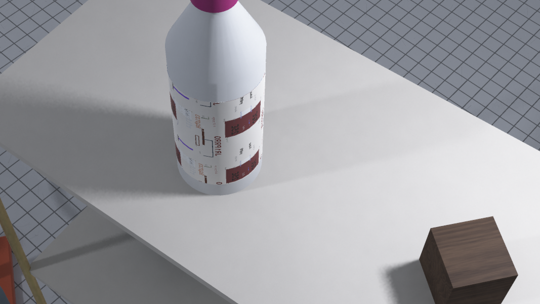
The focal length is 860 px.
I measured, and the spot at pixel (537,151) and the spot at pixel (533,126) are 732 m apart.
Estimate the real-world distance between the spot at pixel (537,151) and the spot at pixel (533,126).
It looks closer to 732 mm, so I'd double-check that 732 m.

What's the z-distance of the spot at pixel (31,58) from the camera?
About 707 mm

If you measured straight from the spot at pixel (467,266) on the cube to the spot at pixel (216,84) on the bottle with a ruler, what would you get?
About 202 mm

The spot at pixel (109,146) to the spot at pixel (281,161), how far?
About 132 mm

